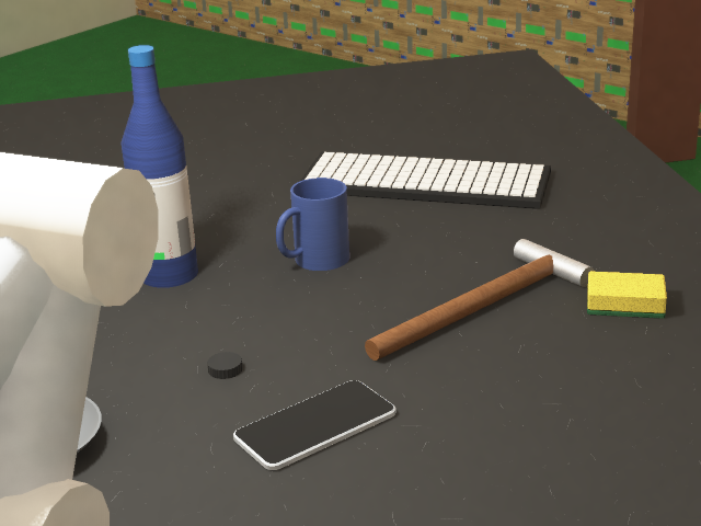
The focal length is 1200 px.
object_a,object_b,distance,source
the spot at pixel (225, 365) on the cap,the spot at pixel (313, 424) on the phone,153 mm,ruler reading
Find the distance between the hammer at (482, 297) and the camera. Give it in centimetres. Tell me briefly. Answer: The depth of the hammer at (482, 297) is 142.5 cm.
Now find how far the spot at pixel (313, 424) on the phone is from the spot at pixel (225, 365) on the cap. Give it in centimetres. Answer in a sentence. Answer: The Euclidean distance from the spot at pixel (225, 365) on the cap to the spot at pixel (313, 424) on the phone measures 15.3 cm.
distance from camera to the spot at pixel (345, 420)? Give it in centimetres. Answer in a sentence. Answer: The z-distance from the camera to the spot at pixel (345, 420) is 123.2 cm.
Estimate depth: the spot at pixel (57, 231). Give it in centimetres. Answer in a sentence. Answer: The camera sees the spot at pixel (57, 231) at a depth of 83.5 cm.
